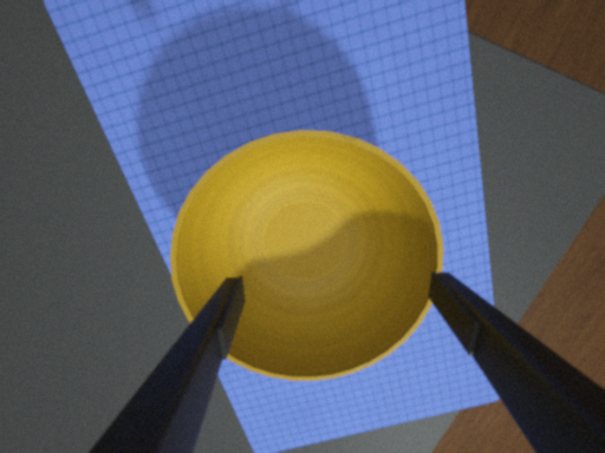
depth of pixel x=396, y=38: 16.5 centimetres
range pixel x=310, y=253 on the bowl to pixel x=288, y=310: 4.4 centimetres
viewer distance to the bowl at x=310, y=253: 19.9 centimetres
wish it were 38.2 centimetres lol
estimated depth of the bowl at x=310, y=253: 19.9 centimetres
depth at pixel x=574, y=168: 19 centimetres
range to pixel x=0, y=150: 17.9 centimetres
